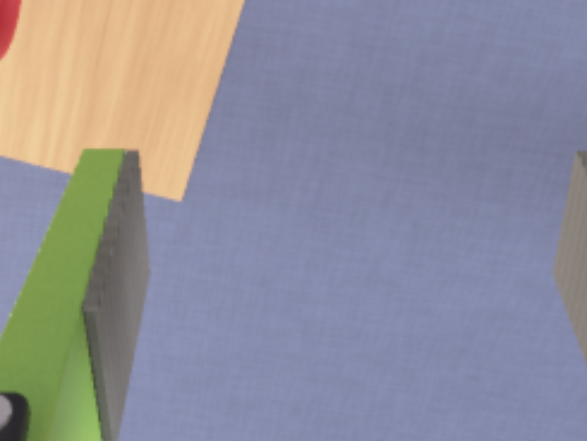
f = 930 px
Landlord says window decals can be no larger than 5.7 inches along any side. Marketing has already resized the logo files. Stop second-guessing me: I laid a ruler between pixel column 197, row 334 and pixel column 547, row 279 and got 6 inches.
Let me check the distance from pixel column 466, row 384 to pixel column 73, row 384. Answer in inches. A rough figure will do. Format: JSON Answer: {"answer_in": 14}
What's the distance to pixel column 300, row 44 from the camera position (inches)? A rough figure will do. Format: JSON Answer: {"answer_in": 13}
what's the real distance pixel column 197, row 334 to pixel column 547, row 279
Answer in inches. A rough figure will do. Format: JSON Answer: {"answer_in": 6}
